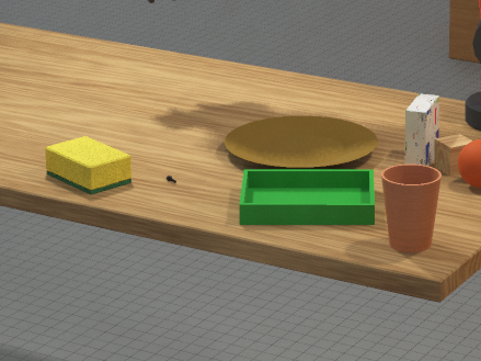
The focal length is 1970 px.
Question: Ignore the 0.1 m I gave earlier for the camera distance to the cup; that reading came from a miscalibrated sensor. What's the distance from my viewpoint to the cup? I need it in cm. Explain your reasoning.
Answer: True span ≈ 6.3 cm
Edge pixels: (386, 208), (436, 208)
Apparent span = 436 - 386 = 50 px
Depth = focal length · true span / apparent span = 1970 · 6.3 / 50 = 248.2 cm
